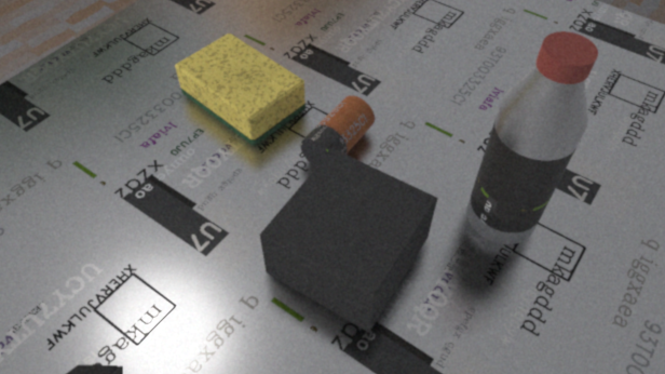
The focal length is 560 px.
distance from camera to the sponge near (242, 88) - 0.472 m
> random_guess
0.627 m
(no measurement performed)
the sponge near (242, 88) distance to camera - 0.472 m
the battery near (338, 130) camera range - 0.445 m
